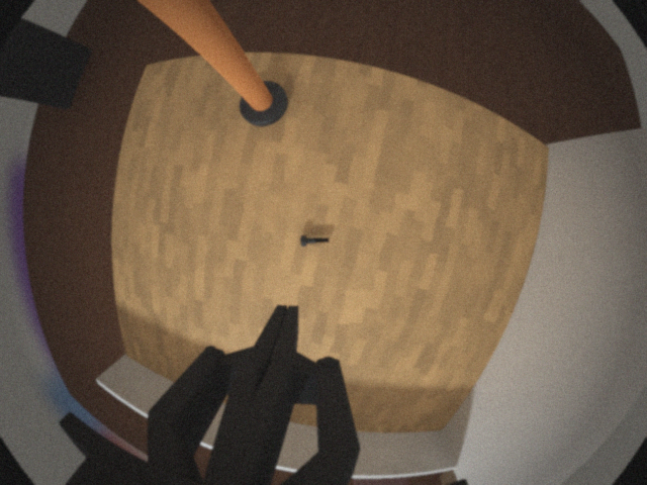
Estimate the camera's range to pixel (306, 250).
0.42 m
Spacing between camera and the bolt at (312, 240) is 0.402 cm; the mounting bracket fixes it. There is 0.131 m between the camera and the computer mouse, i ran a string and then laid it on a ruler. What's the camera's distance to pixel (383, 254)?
0.416 m
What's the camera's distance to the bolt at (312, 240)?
0.402 cm can't be right. It looks like about 0.402 m.
